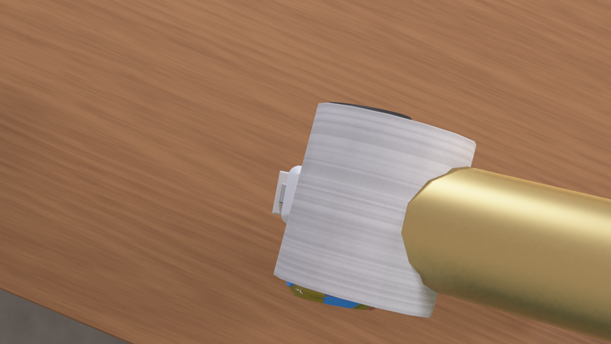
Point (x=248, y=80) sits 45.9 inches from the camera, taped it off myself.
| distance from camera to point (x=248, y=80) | 45.9 inches |
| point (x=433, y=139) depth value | 22.2 inches |
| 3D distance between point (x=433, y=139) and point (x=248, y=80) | 24.4 inches |
